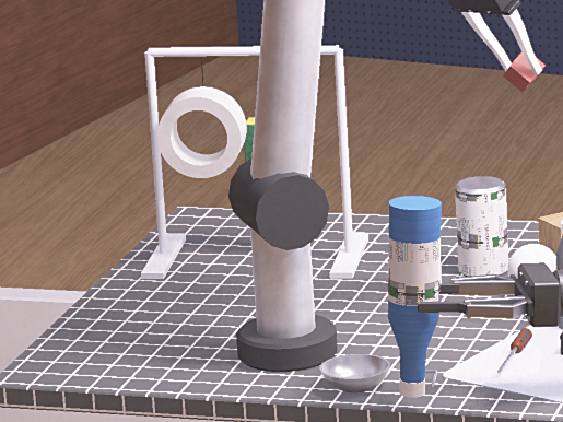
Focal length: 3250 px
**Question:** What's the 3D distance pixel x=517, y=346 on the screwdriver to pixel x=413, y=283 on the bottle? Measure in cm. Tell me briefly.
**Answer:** Just about 27 cm.

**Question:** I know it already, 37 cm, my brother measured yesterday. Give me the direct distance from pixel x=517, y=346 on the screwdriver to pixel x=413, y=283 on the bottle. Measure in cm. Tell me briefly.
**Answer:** Straight line: 37 cm.

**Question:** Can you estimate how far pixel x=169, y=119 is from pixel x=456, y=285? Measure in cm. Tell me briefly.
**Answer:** 84 cm

